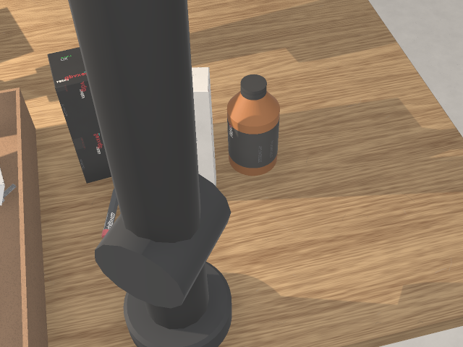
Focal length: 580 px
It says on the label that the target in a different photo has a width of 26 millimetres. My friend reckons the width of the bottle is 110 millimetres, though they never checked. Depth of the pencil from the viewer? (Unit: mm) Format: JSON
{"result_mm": 693}

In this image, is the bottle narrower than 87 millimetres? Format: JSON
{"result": true}

